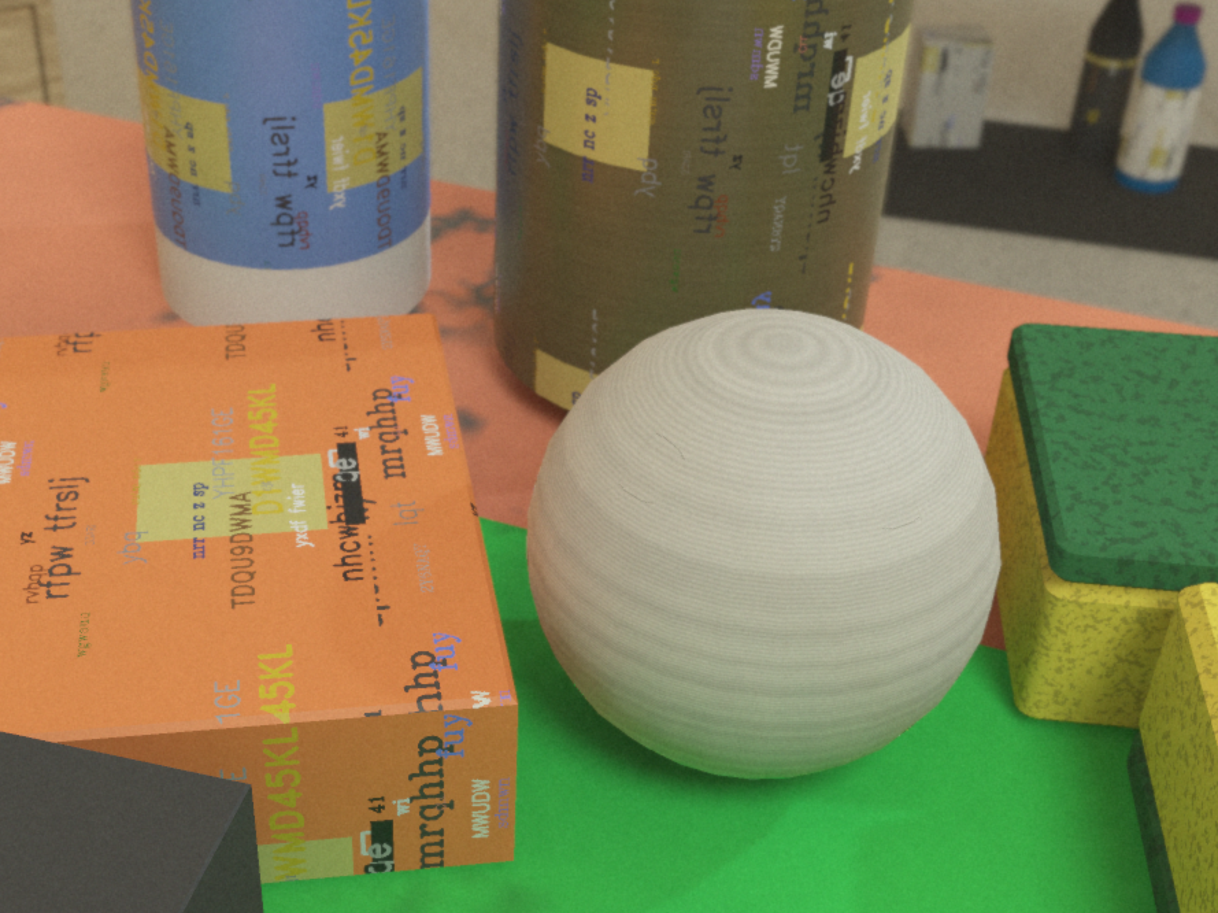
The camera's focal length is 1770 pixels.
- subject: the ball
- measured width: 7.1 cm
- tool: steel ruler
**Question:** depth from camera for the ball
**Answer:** That's 24.8 cm.

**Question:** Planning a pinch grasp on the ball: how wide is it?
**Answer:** 7.1 cm

